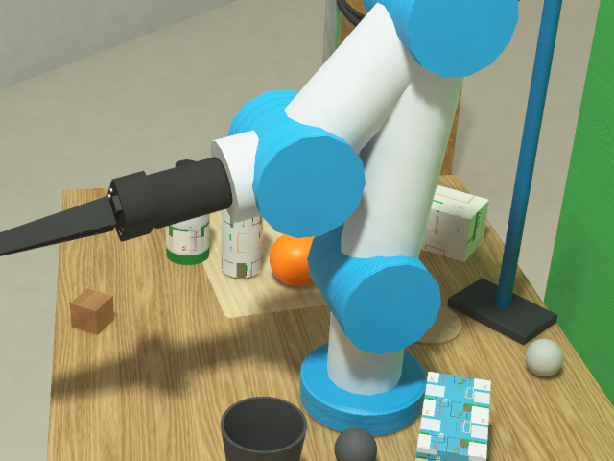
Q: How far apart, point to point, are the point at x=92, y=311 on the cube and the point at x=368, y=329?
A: 0.359 m
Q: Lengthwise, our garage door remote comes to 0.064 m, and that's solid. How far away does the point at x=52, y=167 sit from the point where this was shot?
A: 3.455 m
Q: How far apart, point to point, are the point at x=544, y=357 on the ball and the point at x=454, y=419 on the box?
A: 0.217 m
